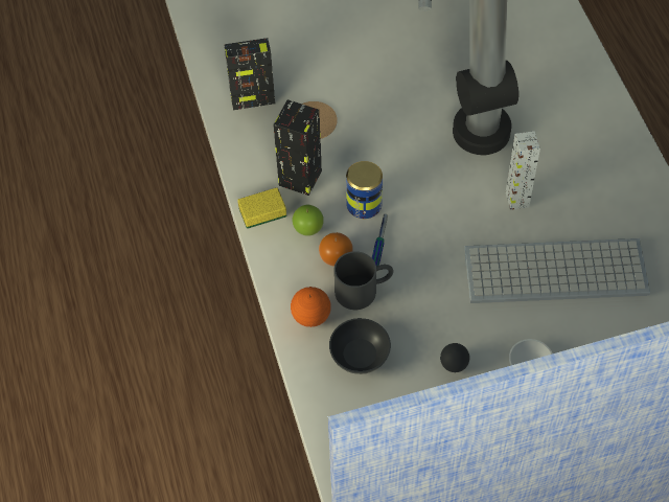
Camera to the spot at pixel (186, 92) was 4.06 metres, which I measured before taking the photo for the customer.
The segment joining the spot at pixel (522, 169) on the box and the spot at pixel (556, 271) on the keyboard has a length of 0.22 metres.
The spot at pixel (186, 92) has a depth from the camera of 4.06 metres.
